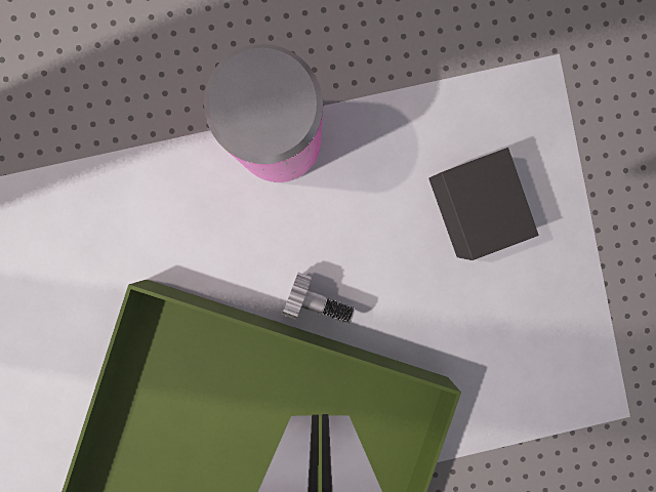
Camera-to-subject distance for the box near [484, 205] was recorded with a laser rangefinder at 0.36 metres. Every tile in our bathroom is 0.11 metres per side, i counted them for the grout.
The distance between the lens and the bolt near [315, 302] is 0.372 metres.
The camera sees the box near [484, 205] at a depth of 0.36 metres.
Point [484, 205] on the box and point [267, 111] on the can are 0.202 metres apart.
